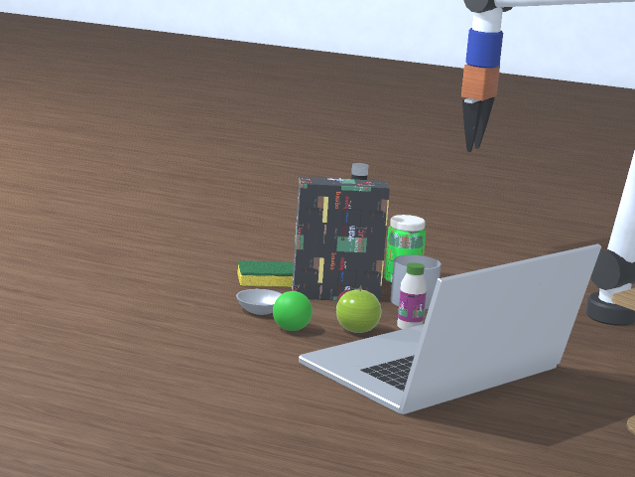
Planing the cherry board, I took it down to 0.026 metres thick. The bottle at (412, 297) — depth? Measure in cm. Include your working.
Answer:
Actual span ≈ 11.1 cm
Opposite edges: (410, 327), (415, 262)
Apparent span = sqrt((415 - 410)^2 + (327 - 262)^2) = 65 px
Focal length ≈ 1310 px
Distance = focal length * actual span / apparent span = 1310 * 11.1 / 65 = 223.7 cm
